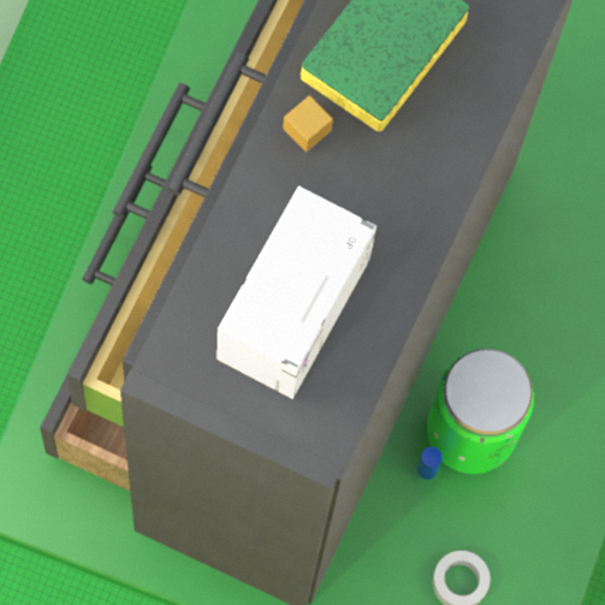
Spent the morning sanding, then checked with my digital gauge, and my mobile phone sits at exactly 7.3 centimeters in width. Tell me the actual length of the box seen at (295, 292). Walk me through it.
Distance ≈ 182.8 cm
Endpoints: (249, 375), (340, 208)
Size in pixels = √((340 − 249)² + (375 − 208)²) = 190 px
Focal length ≈ 2570 px
Physical size = distance × size in pixels ÷ focal length = 182.8 × 190 ÷ 2570 = 13.5 cm
